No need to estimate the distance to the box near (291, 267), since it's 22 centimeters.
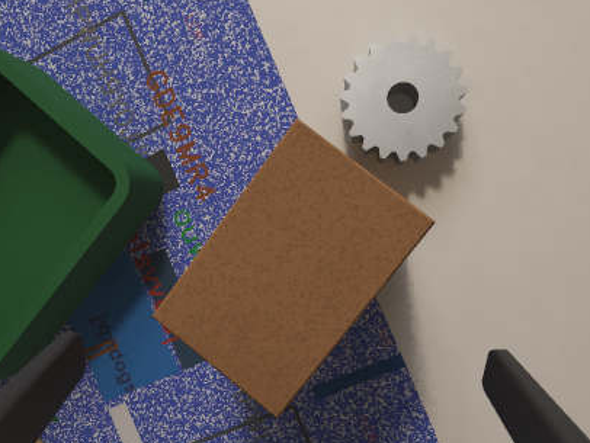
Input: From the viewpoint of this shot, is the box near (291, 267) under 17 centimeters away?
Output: no
